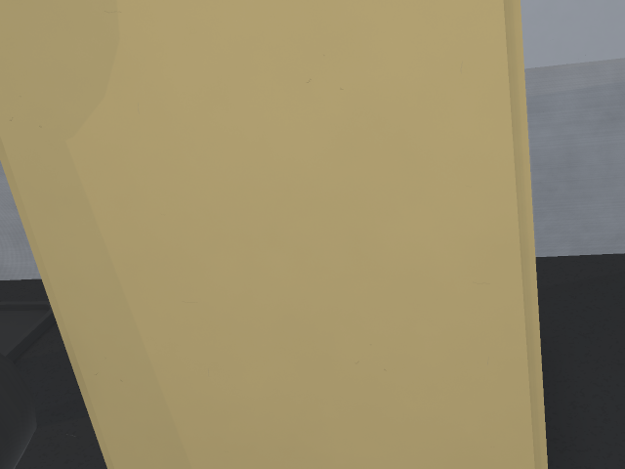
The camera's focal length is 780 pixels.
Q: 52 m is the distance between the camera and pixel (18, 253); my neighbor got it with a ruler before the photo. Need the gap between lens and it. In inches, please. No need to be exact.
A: That 52 m doesn't fit this picture. I'd estimate 52 inches.
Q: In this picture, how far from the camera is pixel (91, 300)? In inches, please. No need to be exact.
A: 17 inches.
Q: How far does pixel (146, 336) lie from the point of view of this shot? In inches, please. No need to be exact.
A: It's 17 inches away.
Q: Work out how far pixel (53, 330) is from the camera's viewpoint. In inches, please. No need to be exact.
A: Maybe 31 inches.
